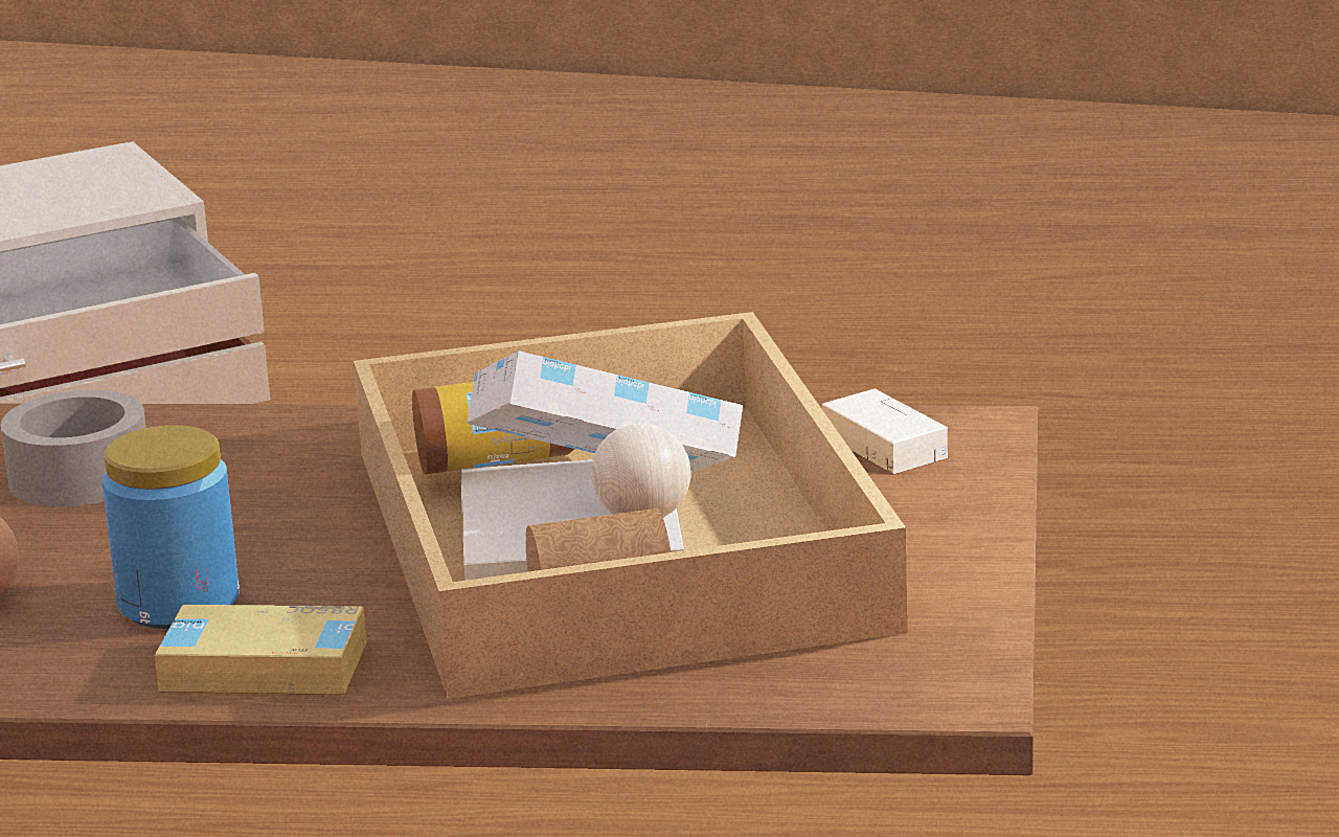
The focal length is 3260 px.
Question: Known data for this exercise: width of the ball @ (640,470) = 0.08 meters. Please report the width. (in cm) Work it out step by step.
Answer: Actual size ≈ 8.0 cm (from the question)
There's nothing to calculate: the width is 8.0 cm.
